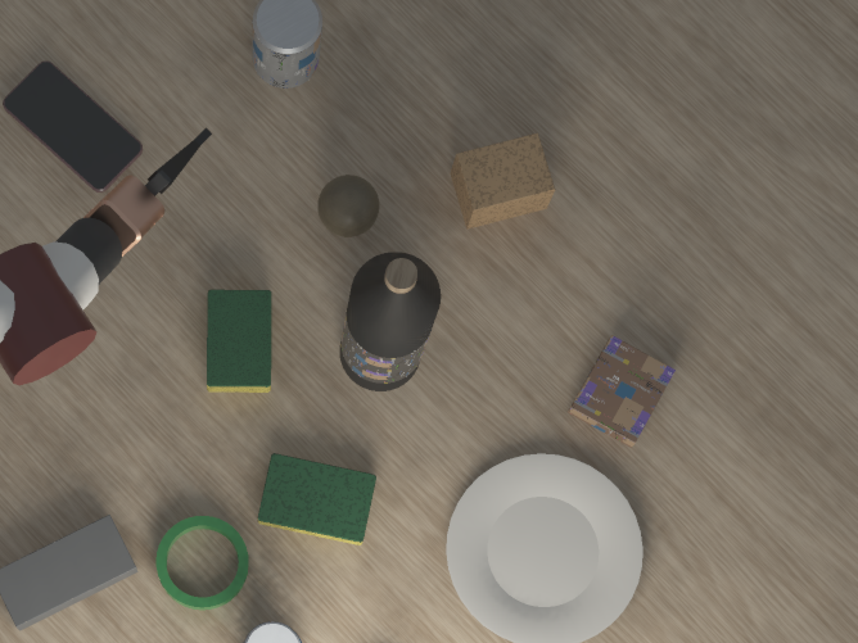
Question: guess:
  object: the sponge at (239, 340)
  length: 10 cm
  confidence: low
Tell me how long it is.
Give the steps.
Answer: Depth ≈ 226.2 cm
Opposite edges: (239, 290), (239, 392)
Apparent size = 392 - 290 = 102 px
Focal length ≈ 2130 px
Real size = depth × apparent size / focal length = 226.2 × 102 / 2130 = 10.8 cm
